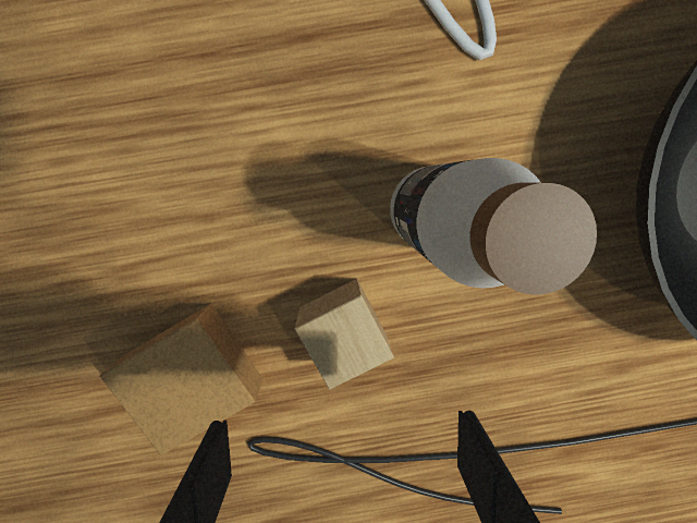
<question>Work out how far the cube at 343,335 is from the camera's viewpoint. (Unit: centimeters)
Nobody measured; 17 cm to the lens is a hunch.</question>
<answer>21.1</answer>
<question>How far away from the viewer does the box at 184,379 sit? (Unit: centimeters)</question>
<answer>22.2</answer>
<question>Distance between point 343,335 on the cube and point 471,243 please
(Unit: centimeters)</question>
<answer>10.3</answer>
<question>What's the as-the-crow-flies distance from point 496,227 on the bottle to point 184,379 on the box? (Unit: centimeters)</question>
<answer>18.1</answer>
